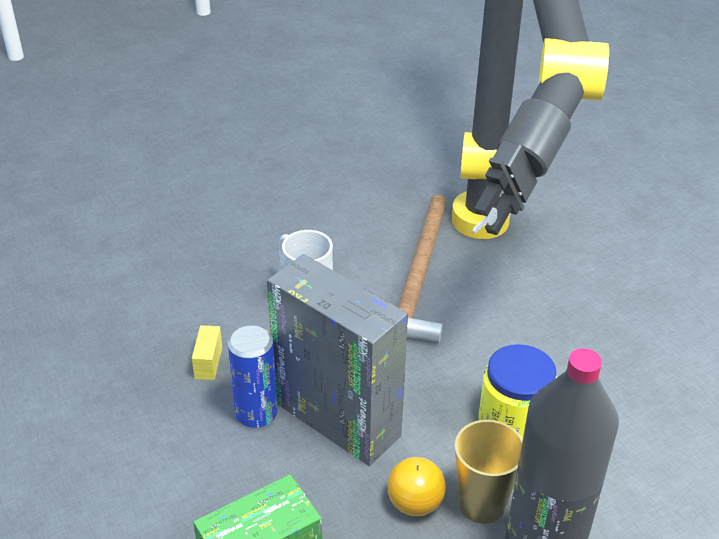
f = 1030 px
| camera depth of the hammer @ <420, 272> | 58 in |
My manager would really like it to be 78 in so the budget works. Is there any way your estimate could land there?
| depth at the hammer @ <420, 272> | 58 in |
